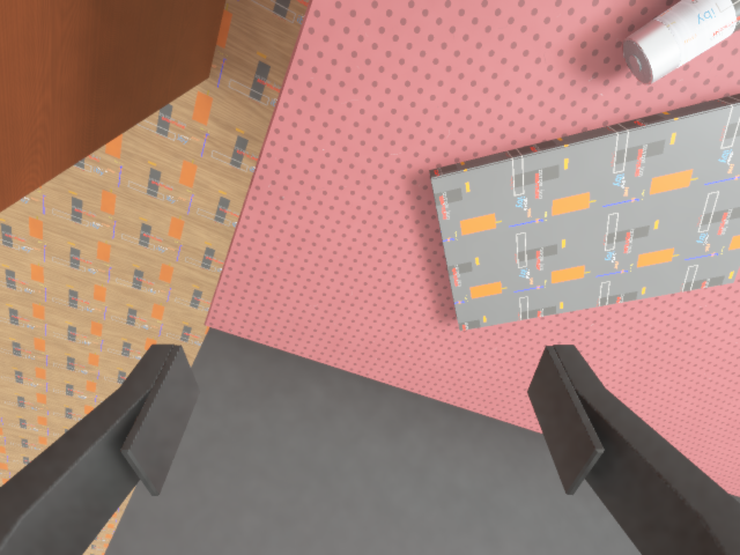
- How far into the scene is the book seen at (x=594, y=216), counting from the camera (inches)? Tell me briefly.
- 12.6 inches or so.
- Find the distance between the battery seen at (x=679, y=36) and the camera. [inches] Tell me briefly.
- 9 inches or so.
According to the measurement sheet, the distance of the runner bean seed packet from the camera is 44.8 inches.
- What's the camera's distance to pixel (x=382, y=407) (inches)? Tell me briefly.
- Depth: 29.9 inches.
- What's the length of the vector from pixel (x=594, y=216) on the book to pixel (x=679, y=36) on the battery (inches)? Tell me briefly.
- Just about 5 inches.
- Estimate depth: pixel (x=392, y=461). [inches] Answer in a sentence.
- That's 26.9 inches.
